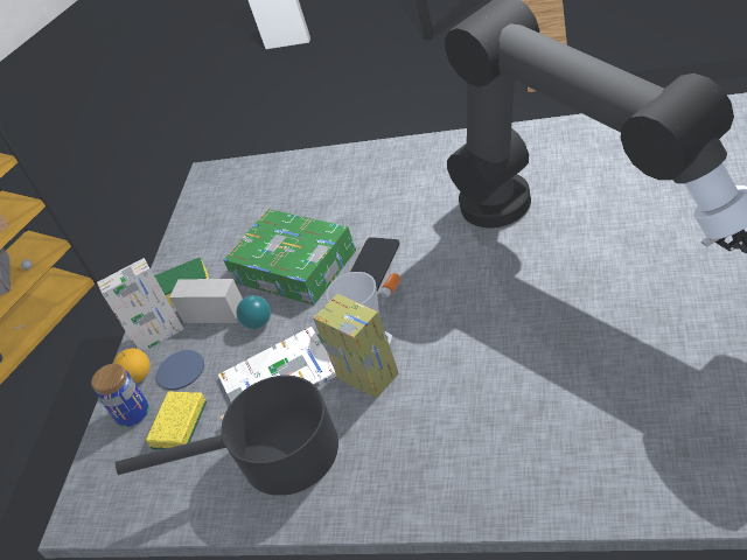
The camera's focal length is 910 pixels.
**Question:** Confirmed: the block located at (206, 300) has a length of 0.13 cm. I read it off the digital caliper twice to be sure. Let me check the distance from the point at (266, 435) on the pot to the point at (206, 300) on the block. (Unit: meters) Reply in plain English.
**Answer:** Roughly 0.32 metres in a straight line.

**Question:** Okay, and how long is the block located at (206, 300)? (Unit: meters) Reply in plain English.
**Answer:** About 0.13 metres, going by the photo. Is 0.13 cm a typo?

